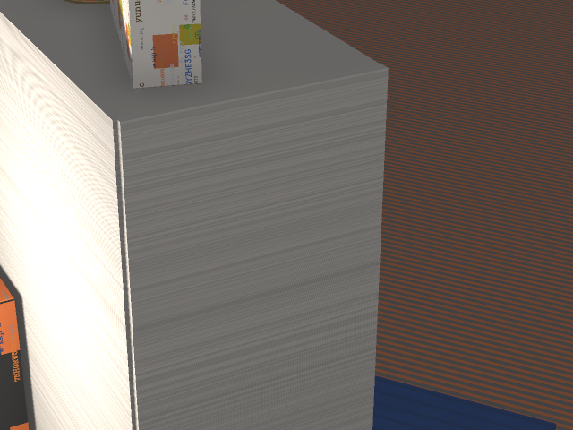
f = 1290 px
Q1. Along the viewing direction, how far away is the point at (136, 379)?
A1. The point at (136, 379) sits 41.7 inches from the camera.

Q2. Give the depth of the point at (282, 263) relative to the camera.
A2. Relative to the camera, the point at (282, 263) sits at a depth of 42.6 inches.

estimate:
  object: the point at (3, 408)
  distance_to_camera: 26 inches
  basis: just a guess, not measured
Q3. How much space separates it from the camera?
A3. Measured from the camera, the point at (3, 408) is 54.4 inches away.

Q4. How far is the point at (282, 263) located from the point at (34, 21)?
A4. The 3D distance between the point at (282, 263) and the point at (34, 21) comes to 12.3 inches.

